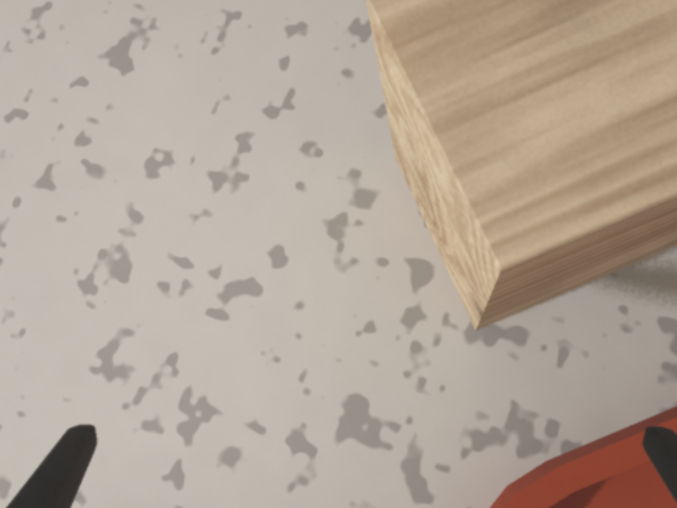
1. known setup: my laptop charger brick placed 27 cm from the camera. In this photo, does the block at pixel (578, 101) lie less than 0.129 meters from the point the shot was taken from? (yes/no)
yes
